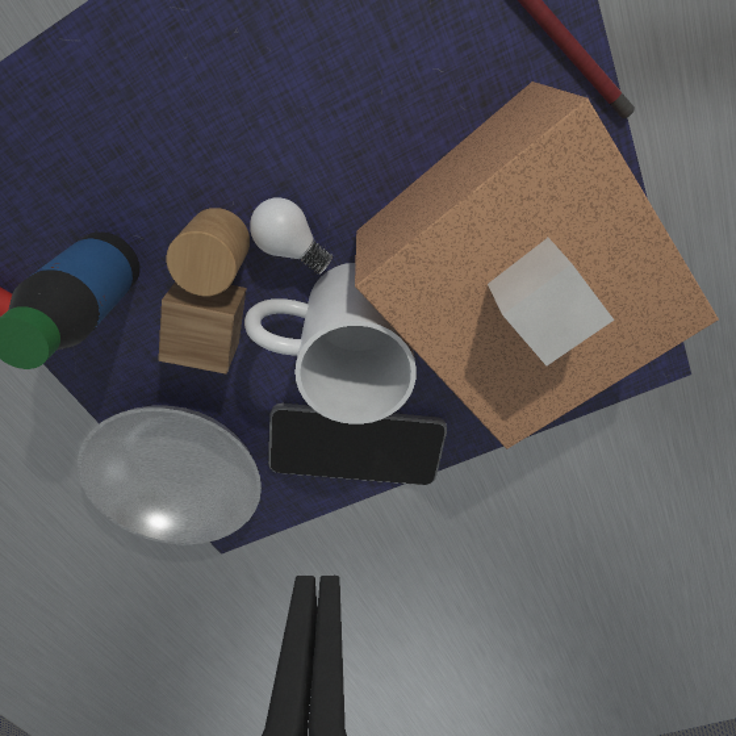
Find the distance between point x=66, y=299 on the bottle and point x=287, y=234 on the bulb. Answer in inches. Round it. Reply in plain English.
About 5 inches, straight-line.
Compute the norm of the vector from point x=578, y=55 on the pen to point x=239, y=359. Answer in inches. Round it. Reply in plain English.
My estimate is 12 inches.
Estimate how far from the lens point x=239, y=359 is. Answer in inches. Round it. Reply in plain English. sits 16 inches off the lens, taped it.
From what you told me, 16 inches.
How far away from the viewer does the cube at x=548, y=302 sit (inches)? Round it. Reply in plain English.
The depth is 10 inches.
